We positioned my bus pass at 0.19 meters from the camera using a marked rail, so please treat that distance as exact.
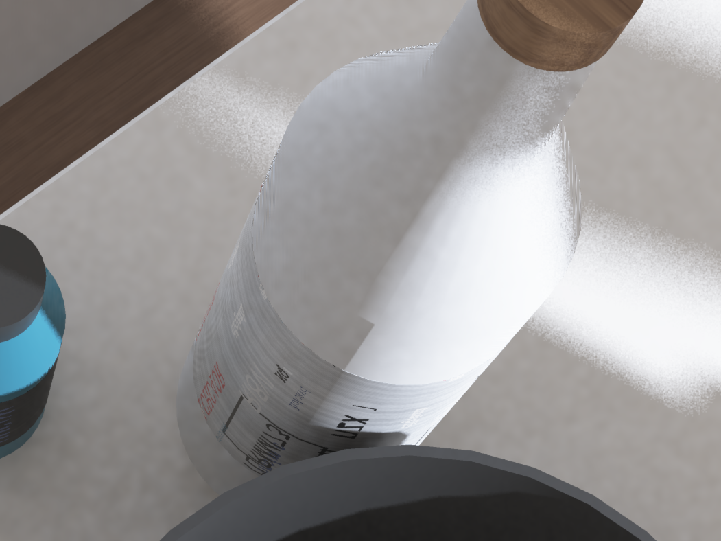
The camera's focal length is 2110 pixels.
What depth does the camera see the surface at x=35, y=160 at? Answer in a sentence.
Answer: I'd say 1.427 meters.
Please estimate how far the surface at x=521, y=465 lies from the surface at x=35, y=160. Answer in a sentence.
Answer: The distance is about 0.909 meters.
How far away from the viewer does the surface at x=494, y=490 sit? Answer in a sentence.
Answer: The camera is 0.581 meters from the surface at x=494, y=490.
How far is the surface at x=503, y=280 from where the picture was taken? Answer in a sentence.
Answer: I'd estimate 0.488 meters.
